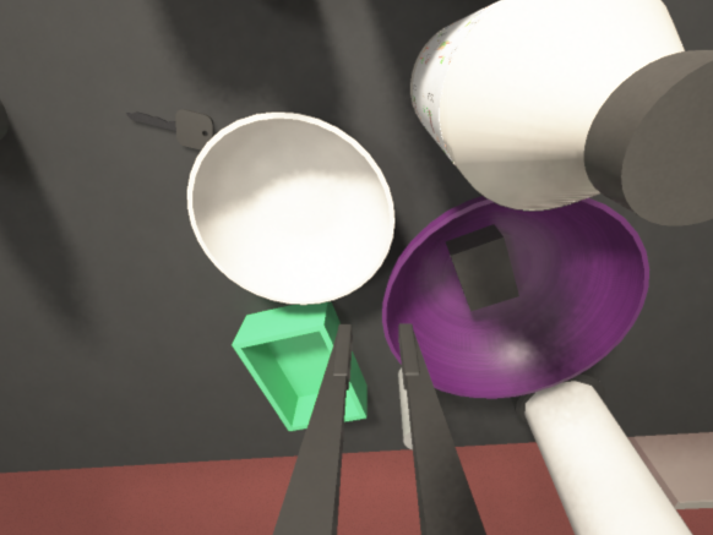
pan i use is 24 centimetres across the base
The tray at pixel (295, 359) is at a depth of 35 centimetres.
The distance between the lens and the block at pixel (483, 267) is 26 centimetres.
